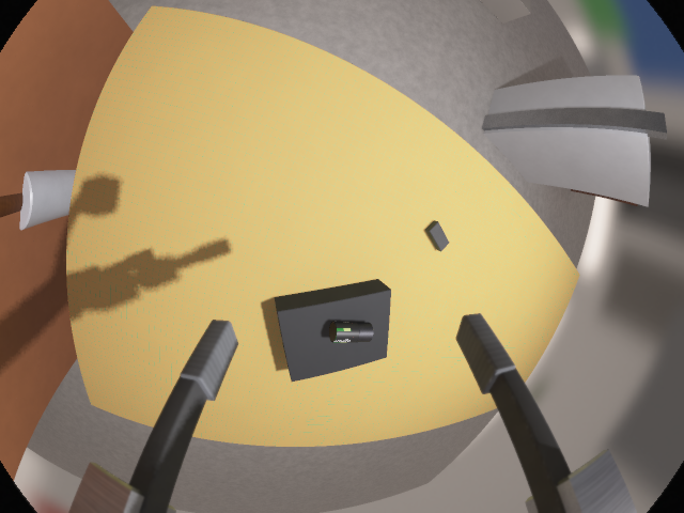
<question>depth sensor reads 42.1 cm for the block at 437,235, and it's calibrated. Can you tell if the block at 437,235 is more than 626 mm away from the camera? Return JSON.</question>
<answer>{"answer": false}</answer>
